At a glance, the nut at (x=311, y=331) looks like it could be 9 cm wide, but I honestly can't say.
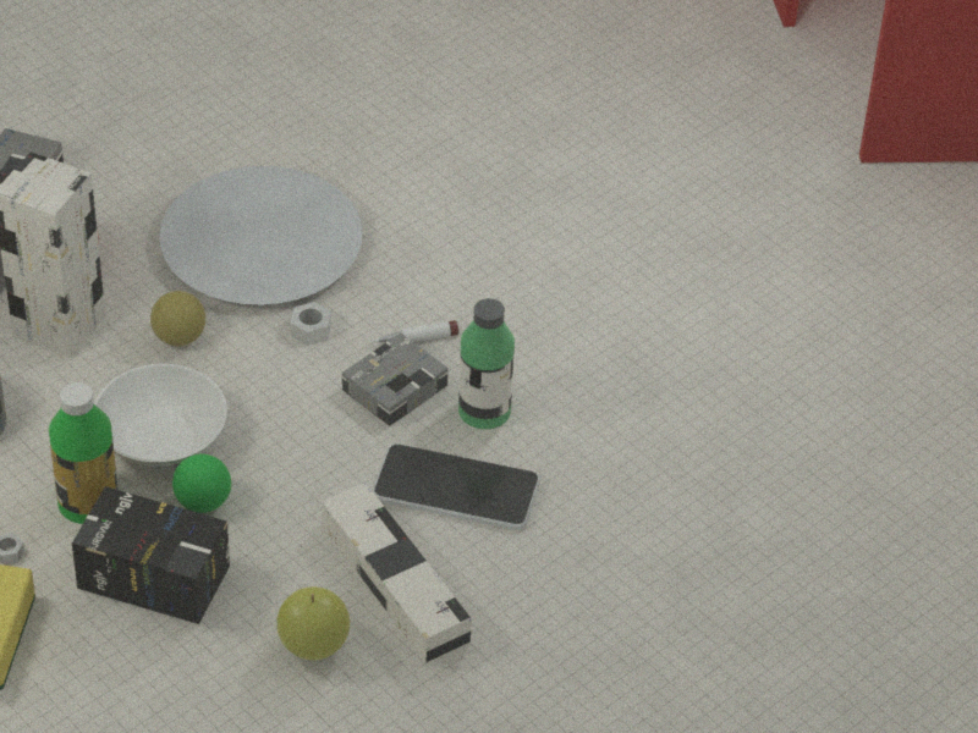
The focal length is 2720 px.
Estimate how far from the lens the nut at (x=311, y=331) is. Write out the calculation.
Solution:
True span ≈ 4.0 cm
Endpoints: (291, 323), (330, 323)
Span in pixels = 330 − 291 = 39 px
Distance = focal length × true span ÷ span in pixels = 2720 × 4.0 ÷ 39 = 279.0 cm
